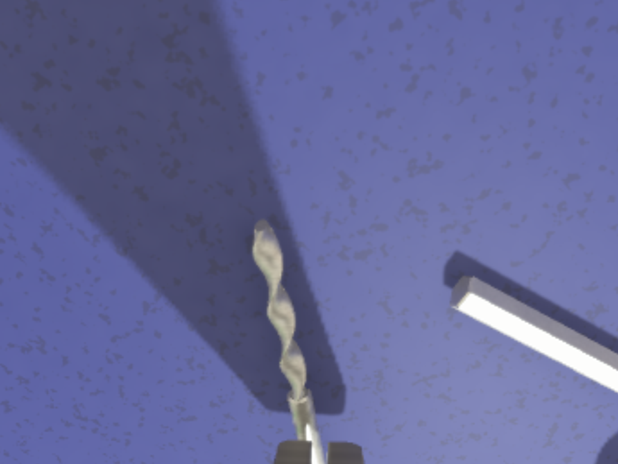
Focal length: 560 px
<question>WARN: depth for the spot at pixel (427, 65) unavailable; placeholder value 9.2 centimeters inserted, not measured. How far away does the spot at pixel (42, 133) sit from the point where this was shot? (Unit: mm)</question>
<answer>Approximately 97 mm</answer>
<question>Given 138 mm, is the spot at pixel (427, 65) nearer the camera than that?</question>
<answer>Yes</answer>
